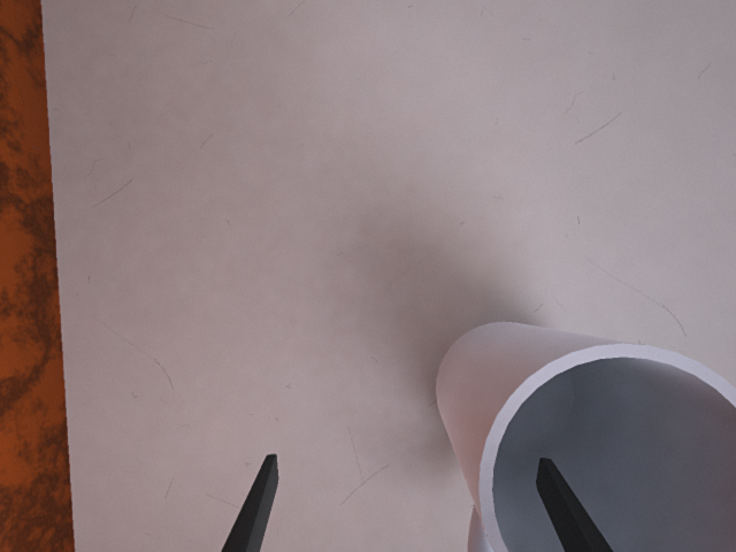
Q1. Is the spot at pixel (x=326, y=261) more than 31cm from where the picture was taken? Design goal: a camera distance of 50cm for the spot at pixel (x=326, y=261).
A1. No

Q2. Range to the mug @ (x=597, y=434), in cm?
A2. 16.7cm

